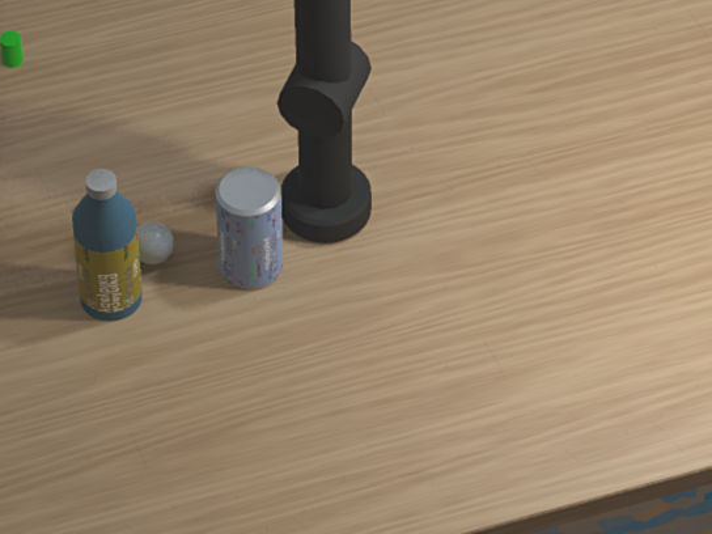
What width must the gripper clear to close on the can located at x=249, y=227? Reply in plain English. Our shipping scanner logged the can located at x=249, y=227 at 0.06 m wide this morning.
0.06 m
